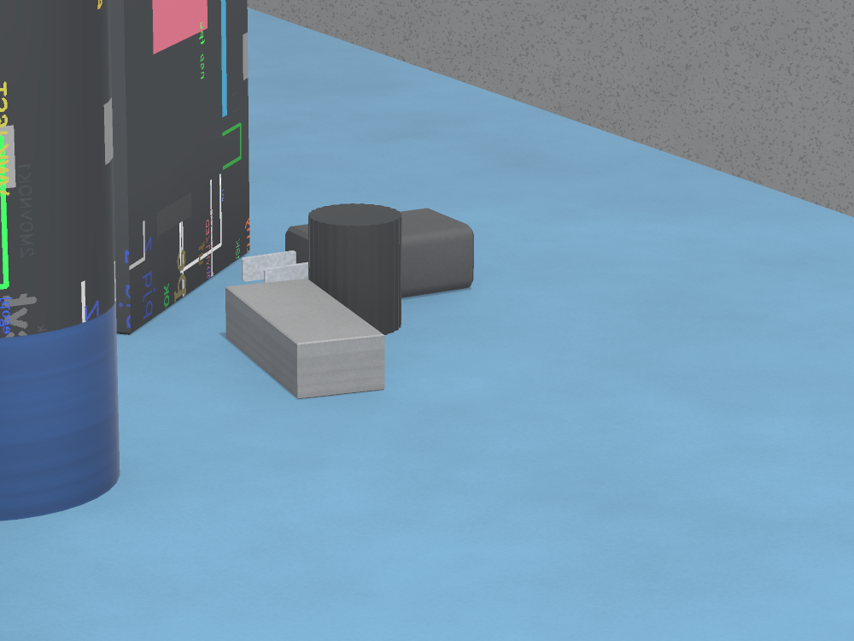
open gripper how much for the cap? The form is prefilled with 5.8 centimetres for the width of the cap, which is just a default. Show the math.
Depth ~ 75.7 cm
Edge pixels: (308, 269), (400, 269)
Span in pixels = 400 - 308 = 92 px
Focal length ~ 2980 px
True span = depth * span in pixels / focal length = 75.7 * 92 / 2980 = 2.3 cm
